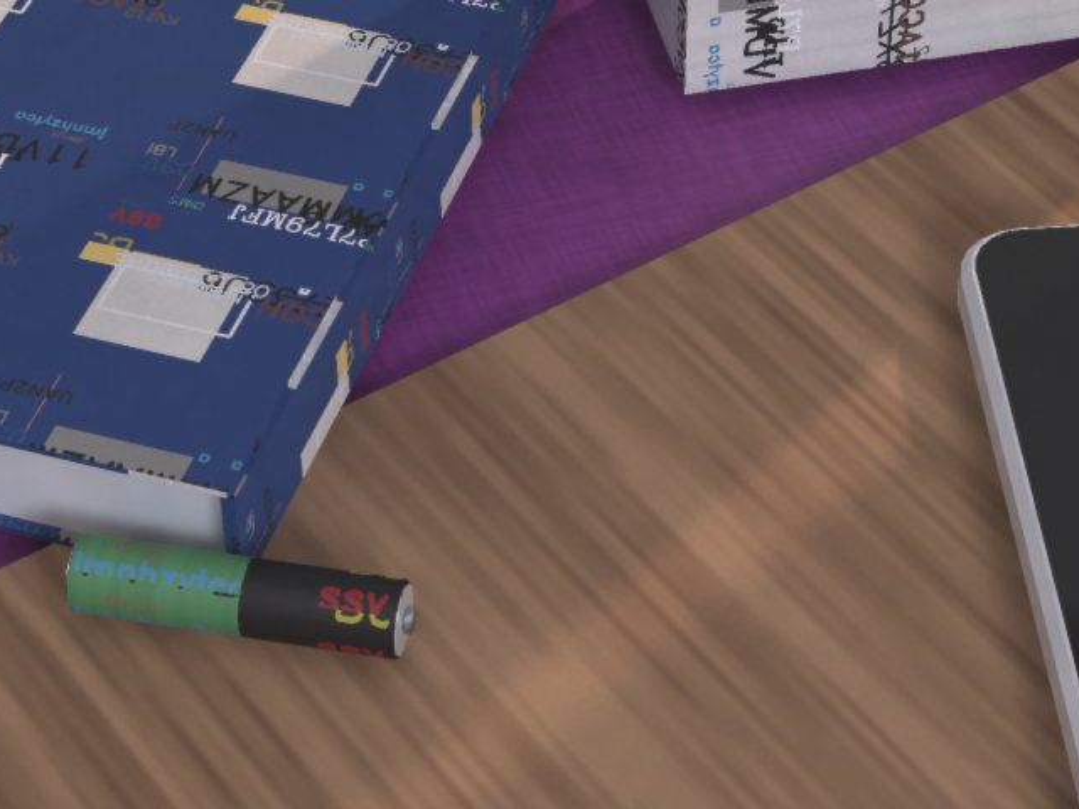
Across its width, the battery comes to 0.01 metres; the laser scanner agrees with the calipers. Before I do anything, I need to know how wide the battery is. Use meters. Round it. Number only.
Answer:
0.01
